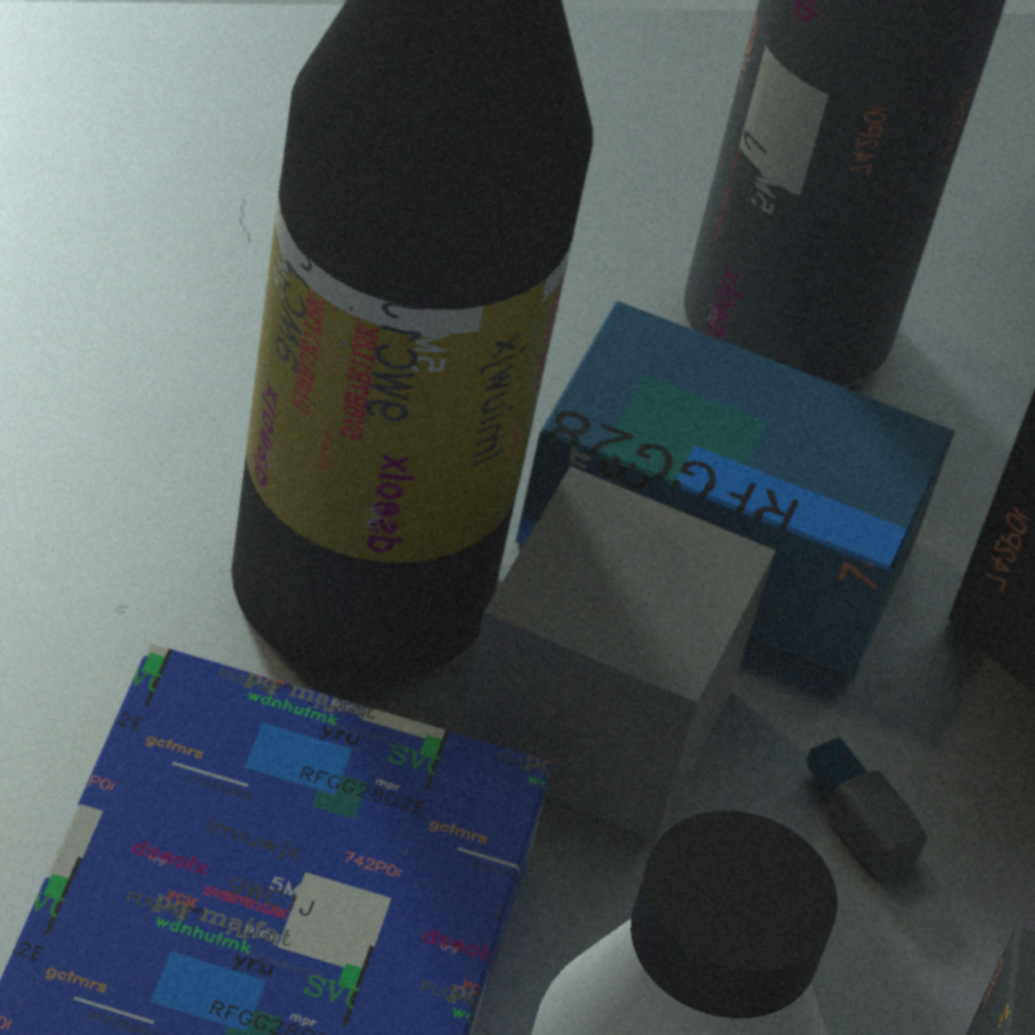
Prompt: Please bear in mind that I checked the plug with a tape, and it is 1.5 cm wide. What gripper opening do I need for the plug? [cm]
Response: 1.5 cm

